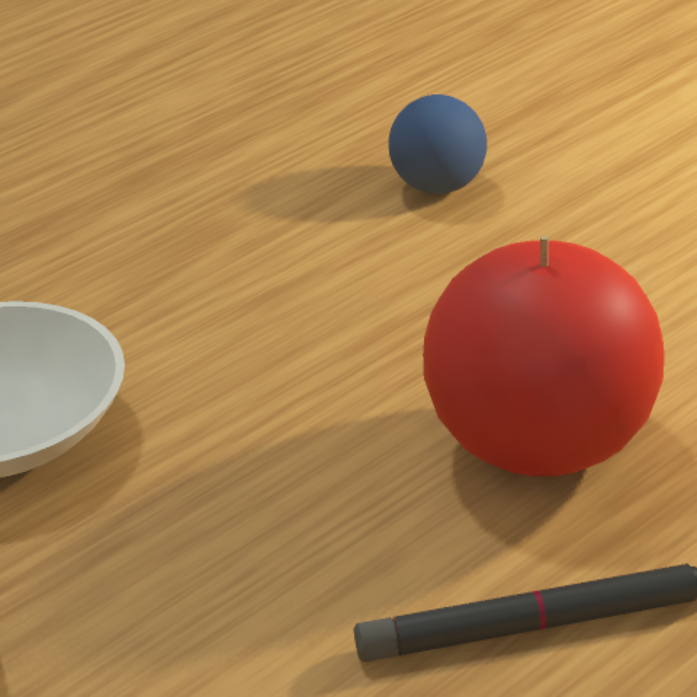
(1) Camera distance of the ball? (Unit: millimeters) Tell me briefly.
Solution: Approximately 741 millimetres.
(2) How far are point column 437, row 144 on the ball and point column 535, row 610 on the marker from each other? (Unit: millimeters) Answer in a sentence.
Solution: That's roughly 243 millimetres.
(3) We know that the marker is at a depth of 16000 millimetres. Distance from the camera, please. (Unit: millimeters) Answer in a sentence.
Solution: That 16000 millimetres doesn't fit this picture. I'd estimate 557 millimetres.
